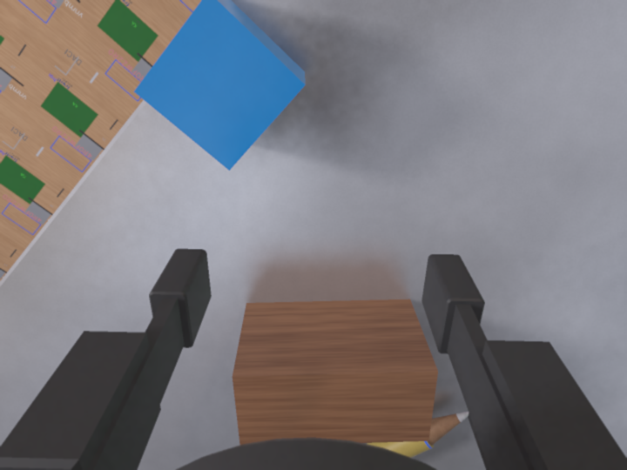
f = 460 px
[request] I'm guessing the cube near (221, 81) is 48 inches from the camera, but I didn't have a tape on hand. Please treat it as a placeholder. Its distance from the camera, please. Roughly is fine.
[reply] 7 inches
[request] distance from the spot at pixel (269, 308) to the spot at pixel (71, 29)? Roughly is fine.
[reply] 42 inches
